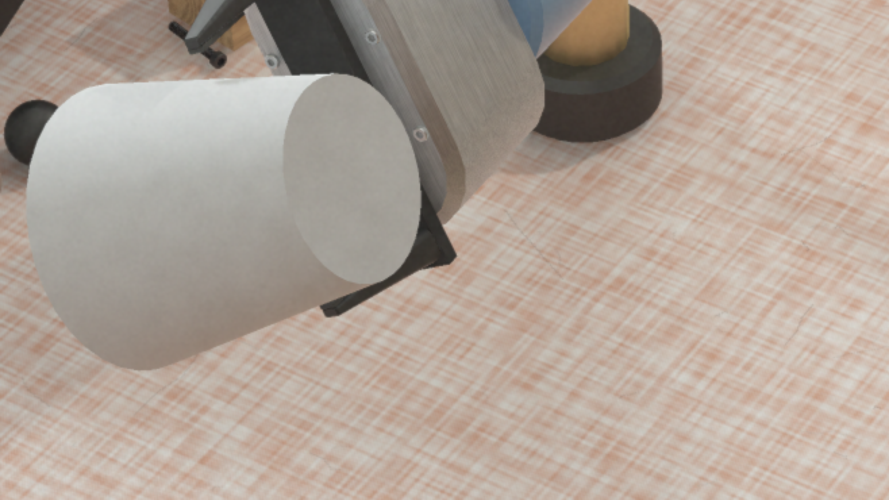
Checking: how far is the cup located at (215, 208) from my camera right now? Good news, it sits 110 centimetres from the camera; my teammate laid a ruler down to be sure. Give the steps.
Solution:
Distance = 110.0 cm (your figure)
Answer: 110.0 cm
